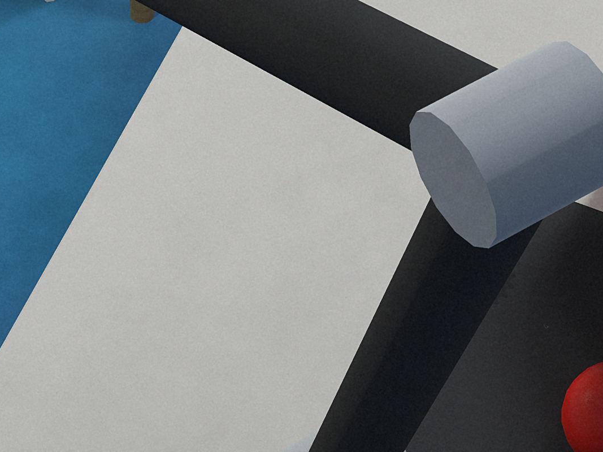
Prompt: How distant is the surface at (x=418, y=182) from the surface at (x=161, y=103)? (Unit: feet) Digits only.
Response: 0.7

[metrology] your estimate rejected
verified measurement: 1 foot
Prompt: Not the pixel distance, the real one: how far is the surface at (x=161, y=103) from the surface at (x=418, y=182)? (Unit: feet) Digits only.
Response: 1

